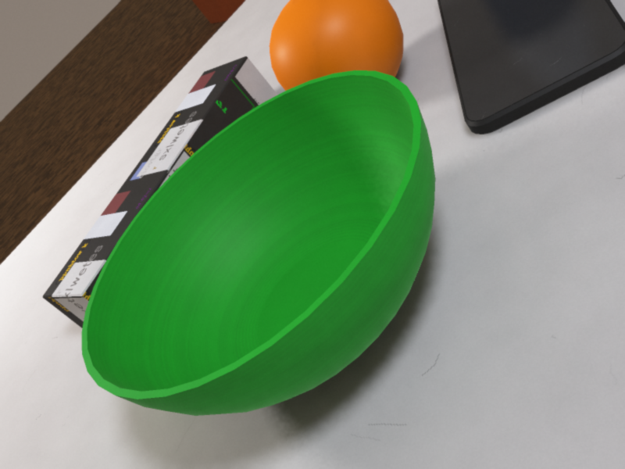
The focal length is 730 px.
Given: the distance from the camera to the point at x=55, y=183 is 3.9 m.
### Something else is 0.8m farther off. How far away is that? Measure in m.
4.7

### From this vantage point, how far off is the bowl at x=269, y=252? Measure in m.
0.47

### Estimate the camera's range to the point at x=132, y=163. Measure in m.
0.778

